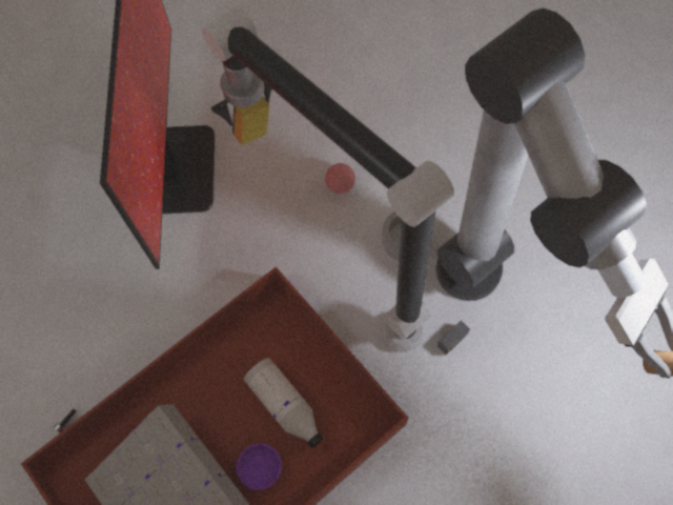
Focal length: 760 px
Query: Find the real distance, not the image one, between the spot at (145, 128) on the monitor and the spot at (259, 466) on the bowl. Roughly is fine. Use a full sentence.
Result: The 3D distance between the spot at (145, 128) on the monitor and the spot at (259, 466) on the bowl comes to 67 cm.
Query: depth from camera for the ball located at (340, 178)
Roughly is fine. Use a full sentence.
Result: Seen from the camera, the ball located at (340, 178) lies at a depth of 163 cm.
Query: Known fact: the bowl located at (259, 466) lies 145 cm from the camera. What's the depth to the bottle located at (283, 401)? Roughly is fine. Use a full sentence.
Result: Along the camera's viewing axis, the bottle located at (283, 401) is 144 cm out.
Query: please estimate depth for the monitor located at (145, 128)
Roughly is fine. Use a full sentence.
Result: Along the camera's viewing axis, the monitor located at (145, 128) is 142 cm out.
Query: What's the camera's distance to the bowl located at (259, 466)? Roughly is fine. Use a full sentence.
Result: The bowl located at (259, 466) sits 145 cm from the camera.
